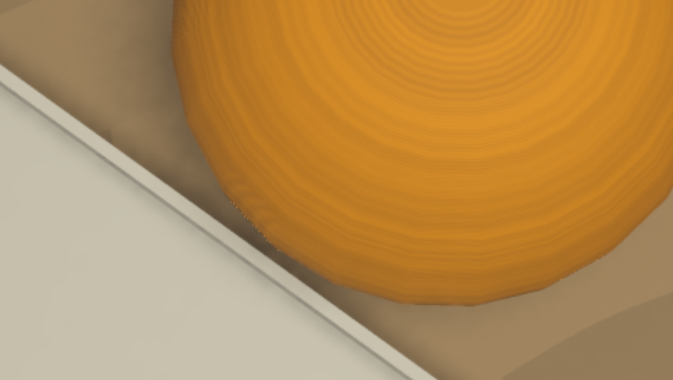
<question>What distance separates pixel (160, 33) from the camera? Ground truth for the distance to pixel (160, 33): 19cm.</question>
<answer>19cm</answer>
